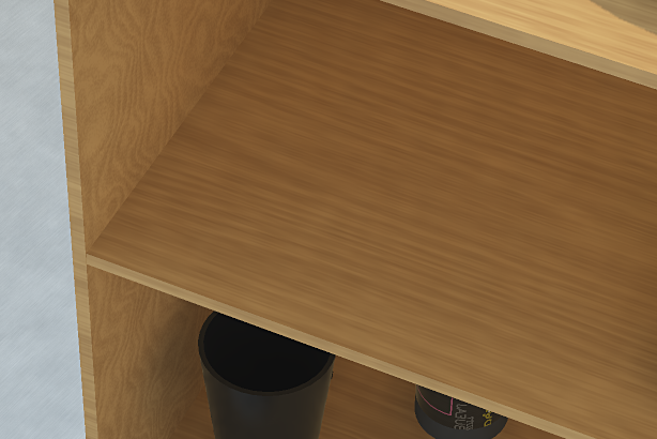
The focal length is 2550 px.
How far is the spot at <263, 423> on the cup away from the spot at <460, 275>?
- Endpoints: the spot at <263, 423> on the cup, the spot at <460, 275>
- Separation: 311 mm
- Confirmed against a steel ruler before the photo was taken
I get 311 mm.
